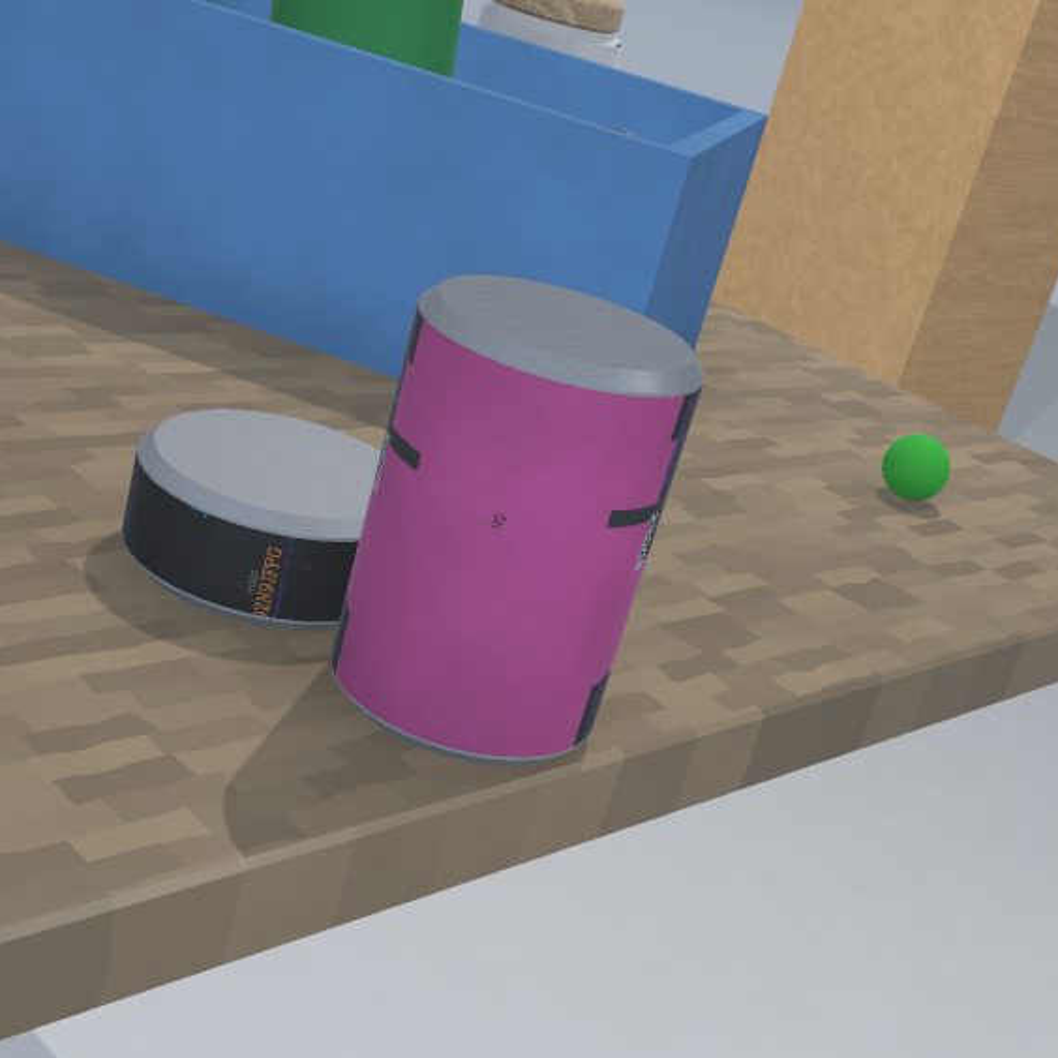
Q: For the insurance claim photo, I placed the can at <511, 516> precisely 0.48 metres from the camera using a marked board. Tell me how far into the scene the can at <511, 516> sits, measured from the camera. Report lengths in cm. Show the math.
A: Depth ≈ 48.0 cm, as given
Answer: 48.0 cm
